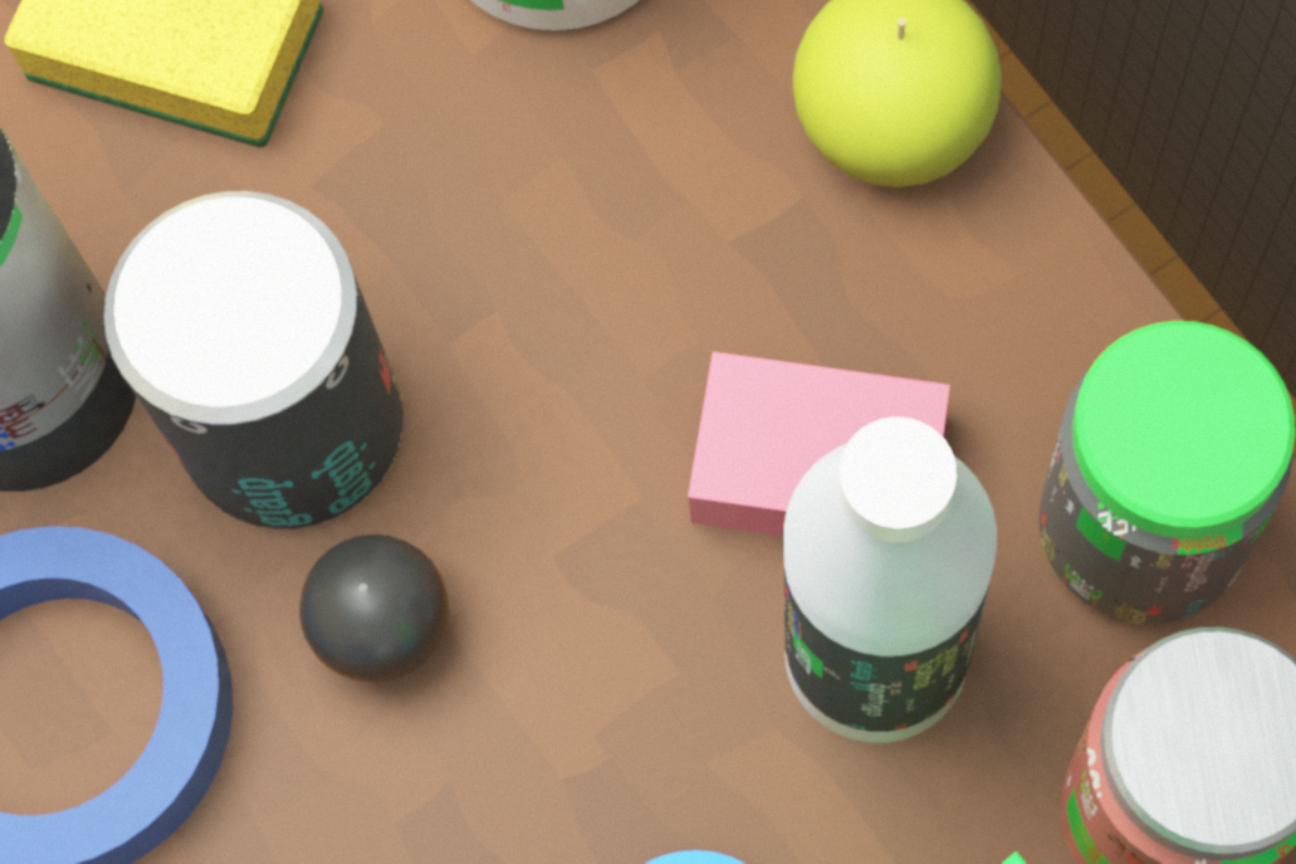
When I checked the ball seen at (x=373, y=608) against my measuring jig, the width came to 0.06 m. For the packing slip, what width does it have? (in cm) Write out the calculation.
Real span = 6.0 cm, as given
So the width is 6.0 cm.
